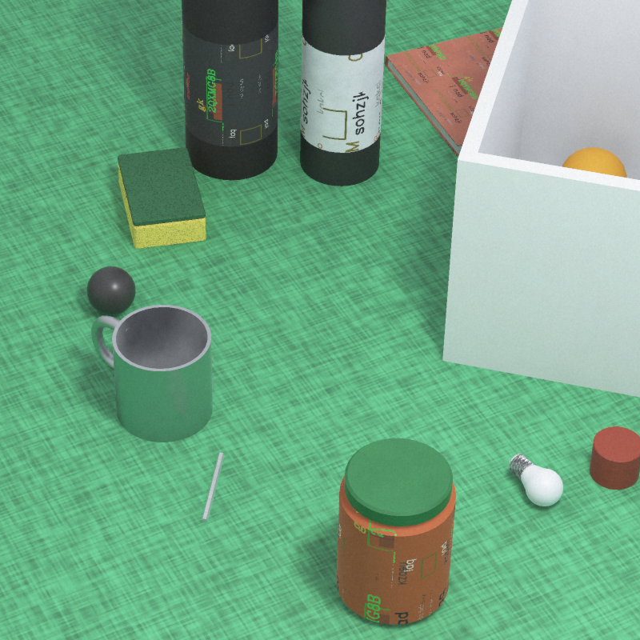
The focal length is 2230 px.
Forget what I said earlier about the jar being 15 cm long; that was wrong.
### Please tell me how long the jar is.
14 cm

